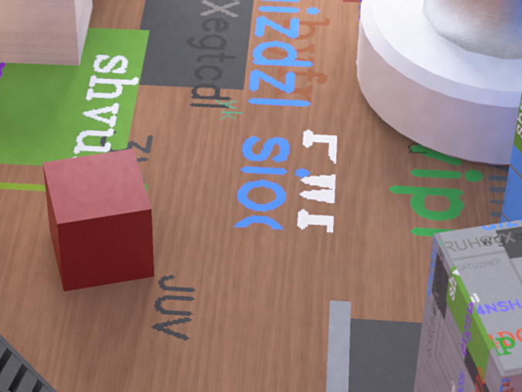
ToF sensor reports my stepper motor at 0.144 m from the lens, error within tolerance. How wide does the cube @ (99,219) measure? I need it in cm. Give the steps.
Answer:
Distance from the camera ≈ 53.1 cm
Edge pixels: (50, 227), (151, 211)
Apparent size = √((151 − 50)² + (227 − 211)²) = 102 px
Focal length ≈ 1570 px
True size = distance from the camera × apparent size ÷ focal length = 53.1 × 102 ÷ 1570 = 3.4 cm
